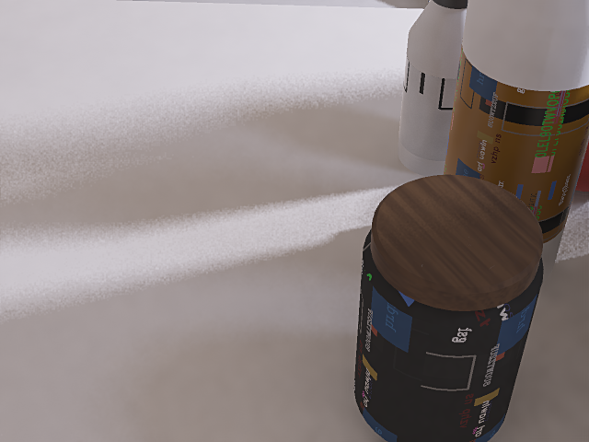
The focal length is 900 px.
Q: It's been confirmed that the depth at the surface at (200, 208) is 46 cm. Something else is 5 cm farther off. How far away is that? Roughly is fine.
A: 51 cm
